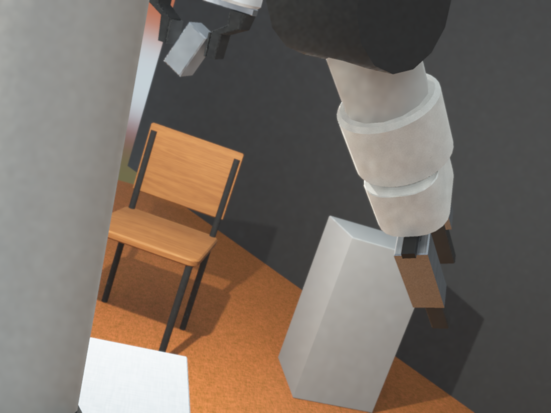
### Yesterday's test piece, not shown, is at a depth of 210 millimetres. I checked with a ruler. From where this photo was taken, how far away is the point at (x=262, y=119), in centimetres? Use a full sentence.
The depth of the point at (x=262, y=119) is 410.2 centimetres.

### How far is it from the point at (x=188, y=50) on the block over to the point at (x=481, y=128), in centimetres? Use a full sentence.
A straight line from the point at (x=188, y=50) on the block to the point at (x=481, y=128) would be 254.4 centimetres long.

